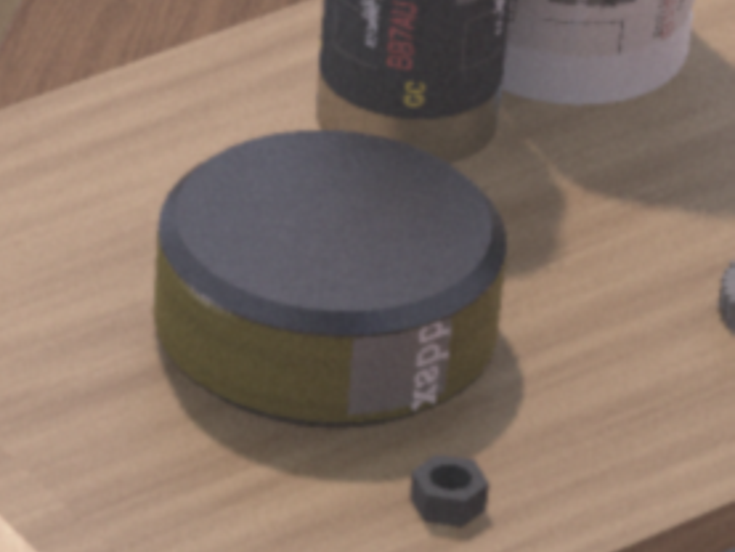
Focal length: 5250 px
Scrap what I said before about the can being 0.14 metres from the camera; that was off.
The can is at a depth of 1.26 metres.
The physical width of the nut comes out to 0.02 metres.
